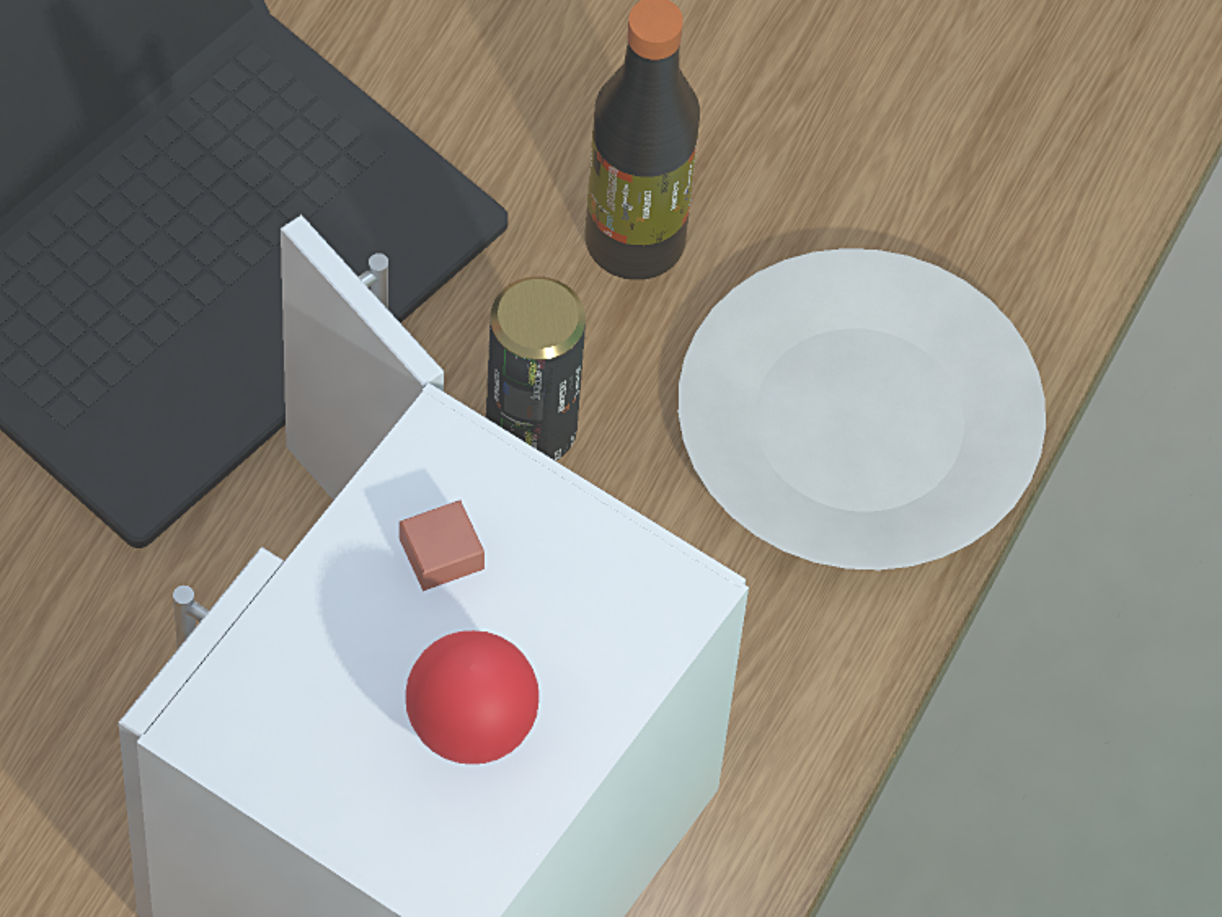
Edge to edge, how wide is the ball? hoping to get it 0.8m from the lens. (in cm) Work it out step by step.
Depth ≈ 241.9 cm
Opposite edges: (406, 705), (537, 689)
Size in pixels = √((537 − 406)² + (705 − 689)²) = 132 px
Focal length ≈ 4900 px
True size = depth × size in pixels ÷ focal length = 241.9 × 132 ÷ 4900 = 6.5 cm
